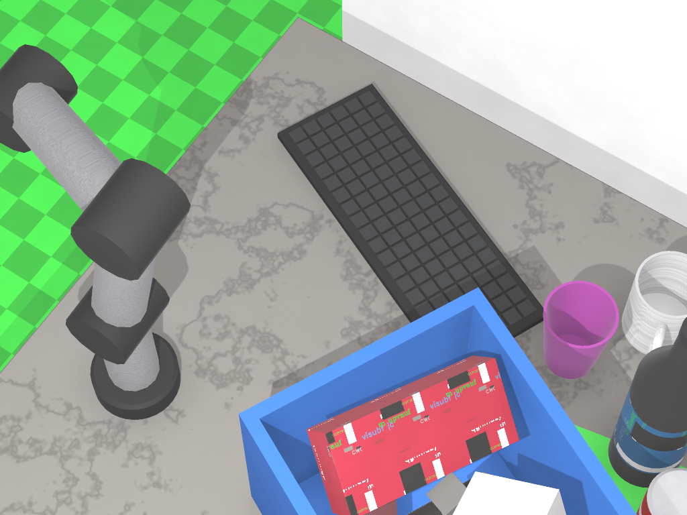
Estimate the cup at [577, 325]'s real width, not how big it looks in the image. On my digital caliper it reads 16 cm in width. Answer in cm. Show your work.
True span ≈ 16.0 cm (as stated)
No estimate is needed, so the answer is 16.0 cm.
